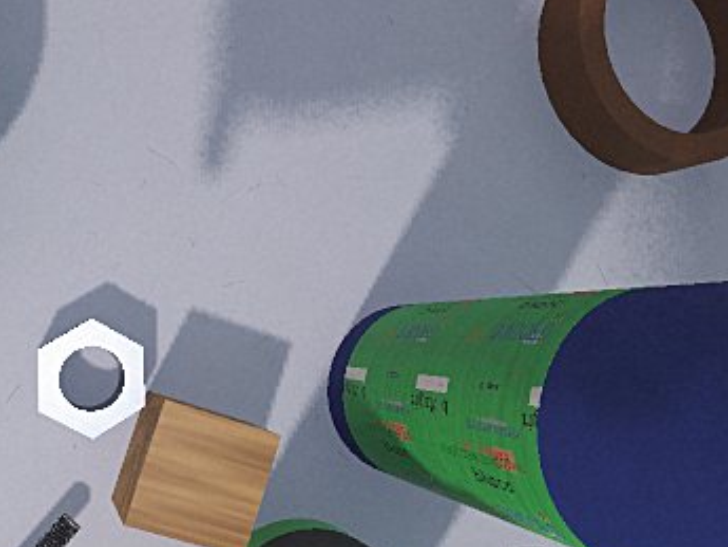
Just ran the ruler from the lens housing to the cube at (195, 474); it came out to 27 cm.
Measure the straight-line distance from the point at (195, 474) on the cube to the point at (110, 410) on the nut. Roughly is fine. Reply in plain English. I get 4 cm.
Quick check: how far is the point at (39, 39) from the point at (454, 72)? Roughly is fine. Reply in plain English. It comes to 19 cm.
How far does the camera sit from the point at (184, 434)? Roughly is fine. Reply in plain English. The depth is 27 cm.
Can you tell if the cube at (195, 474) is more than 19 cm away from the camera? yep
